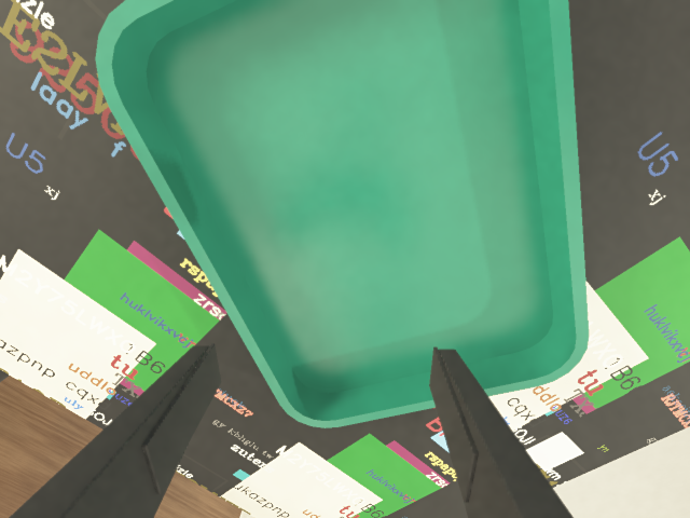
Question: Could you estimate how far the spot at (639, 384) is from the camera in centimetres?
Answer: Estimated at 18.7 centimetres.

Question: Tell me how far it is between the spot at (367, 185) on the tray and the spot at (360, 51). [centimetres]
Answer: Approximately 5.1 centimetres.

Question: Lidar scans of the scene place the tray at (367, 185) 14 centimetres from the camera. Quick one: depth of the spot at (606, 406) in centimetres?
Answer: It's 18.8 centimetres away.

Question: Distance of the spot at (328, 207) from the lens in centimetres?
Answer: That's 14.5 centimetres.

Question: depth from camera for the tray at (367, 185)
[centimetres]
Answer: The camera is 14 centimetres from the tray at (367, 185).

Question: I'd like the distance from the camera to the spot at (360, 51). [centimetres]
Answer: The depth is 12 centimetres.

